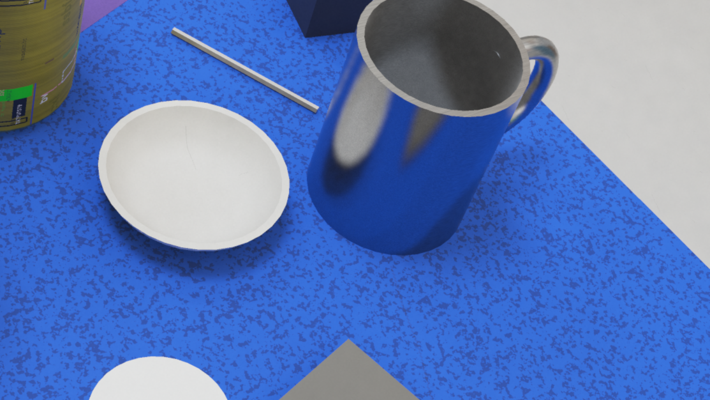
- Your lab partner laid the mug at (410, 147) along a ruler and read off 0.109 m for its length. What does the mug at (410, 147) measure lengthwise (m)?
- 0.109 metres
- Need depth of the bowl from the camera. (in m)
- about 0.598 metres
